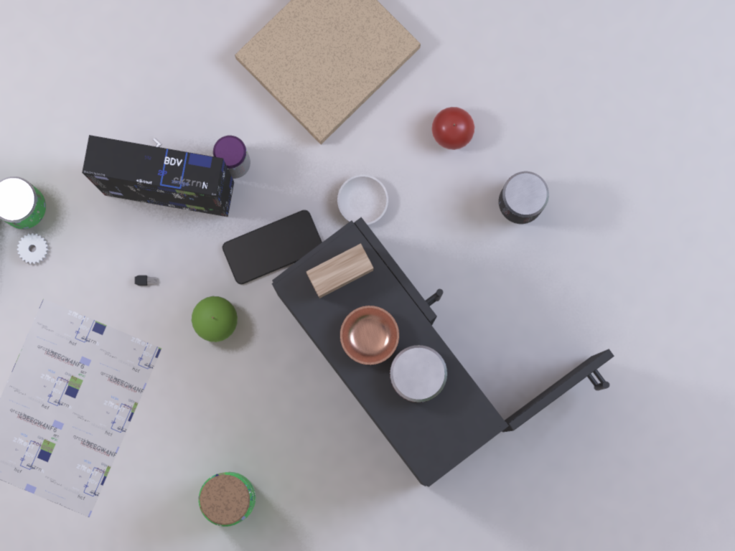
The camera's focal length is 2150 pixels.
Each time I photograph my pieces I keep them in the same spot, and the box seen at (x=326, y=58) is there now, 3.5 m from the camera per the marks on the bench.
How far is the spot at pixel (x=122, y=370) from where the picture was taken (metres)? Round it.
approximately 3.5 m
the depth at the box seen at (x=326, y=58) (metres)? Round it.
3.5 m
